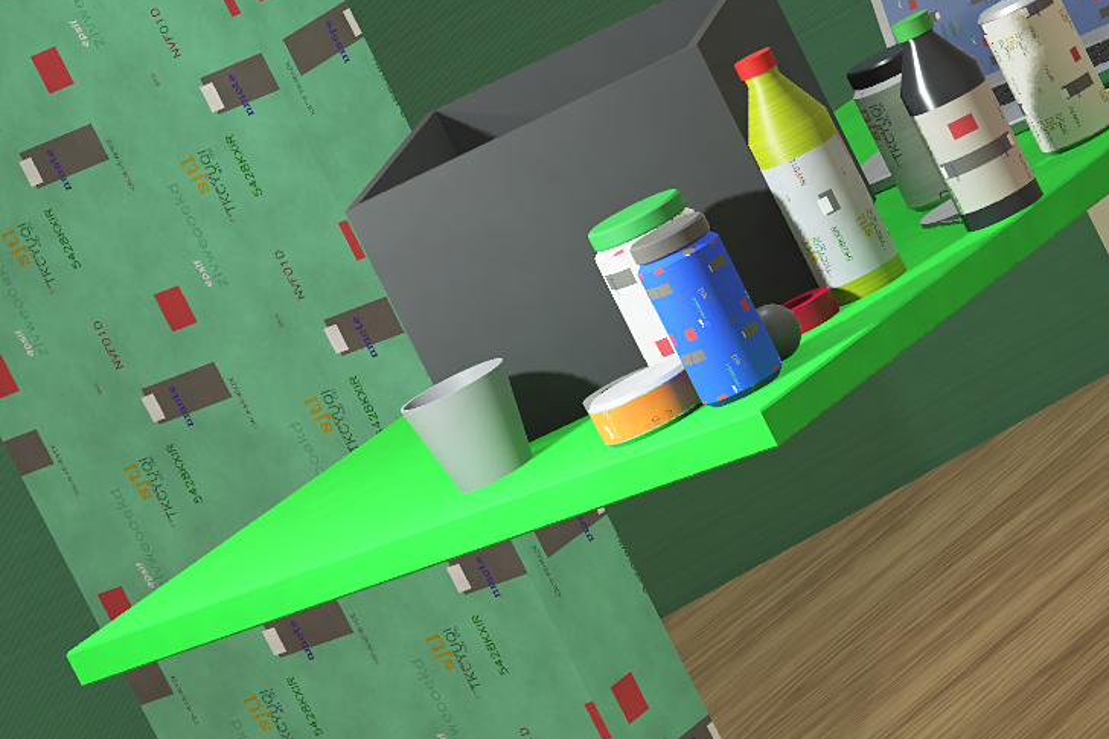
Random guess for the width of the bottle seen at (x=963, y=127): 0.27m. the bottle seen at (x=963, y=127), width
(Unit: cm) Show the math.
Depth ≈ 553.0 cm
Edge pixels: (921, 135), (995, 98)
Size in the image = sqrt((995 - 921)^2 + (135 - 98)^2) = 83 px
Focal length ≈ 7360 px
Real size = depth * size in the image / focal length = 553.0 * 83 / 7360 = 6.2 cm
